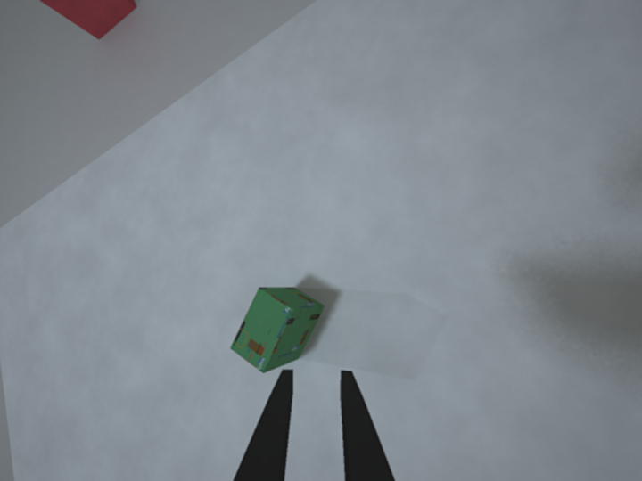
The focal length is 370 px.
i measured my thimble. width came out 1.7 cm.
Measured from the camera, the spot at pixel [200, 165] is 44.8 cm away.
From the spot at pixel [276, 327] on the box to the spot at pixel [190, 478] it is 23.7 cm.
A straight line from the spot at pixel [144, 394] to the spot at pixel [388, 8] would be 51.3 cm long.
